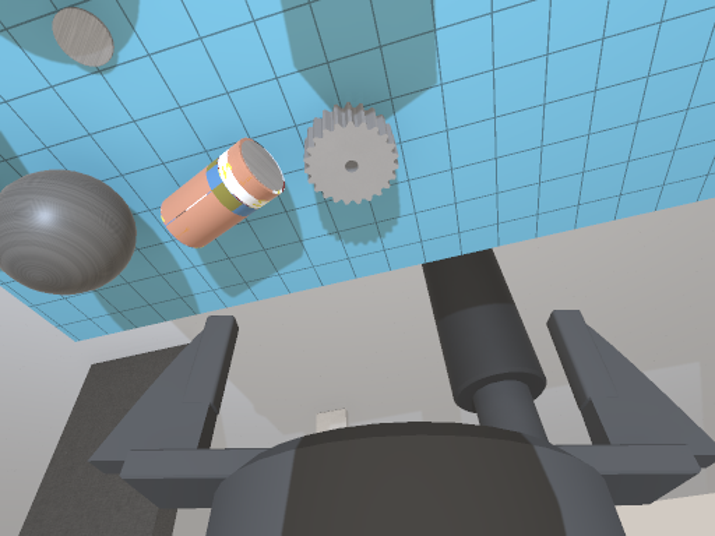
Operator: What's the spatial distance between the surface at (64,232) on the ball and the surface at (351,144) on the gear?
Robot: 13.9 centimeters
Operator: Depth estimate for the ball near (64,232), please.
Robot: 19.4 centimeters
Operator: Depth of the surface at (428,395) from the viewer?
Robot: 195.6 centimeters
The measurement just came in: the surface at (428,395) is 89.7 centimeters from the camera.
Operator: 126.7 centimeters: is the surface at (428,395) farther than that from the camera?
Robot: No
